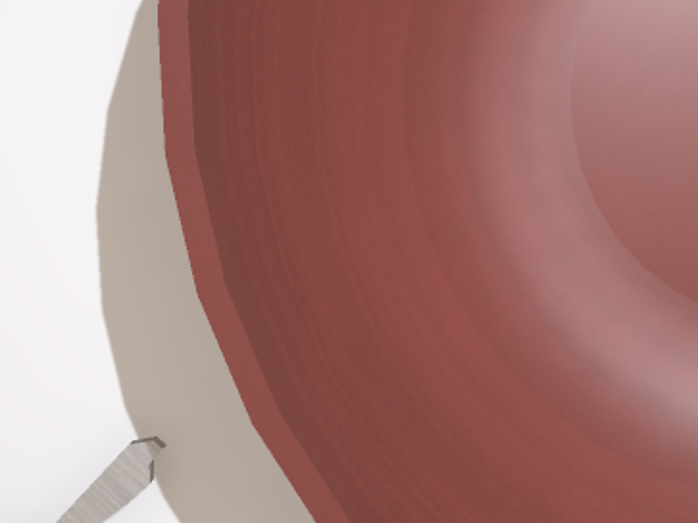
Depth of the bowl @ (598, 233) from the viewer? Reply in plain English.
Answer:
Approximately 134mm.
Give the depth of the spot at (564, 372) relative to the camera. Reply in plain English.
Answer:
Estimated at 130mm.
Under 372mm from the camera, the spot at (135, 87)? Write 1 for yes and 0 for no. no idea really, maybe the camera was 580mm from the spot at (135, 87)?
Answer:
1
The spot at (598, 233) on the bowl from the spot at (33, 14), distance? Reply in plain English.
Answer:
About 87mm.
